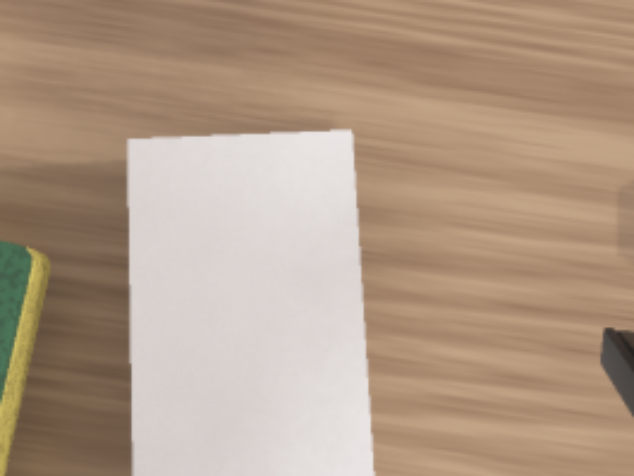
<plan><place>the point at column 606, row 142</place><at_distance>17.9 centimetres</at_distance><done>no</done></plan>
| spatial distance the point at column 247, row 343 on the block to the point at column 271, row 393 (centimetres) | 1.1 |
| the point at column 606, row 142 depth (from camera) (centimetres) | 23.9 |
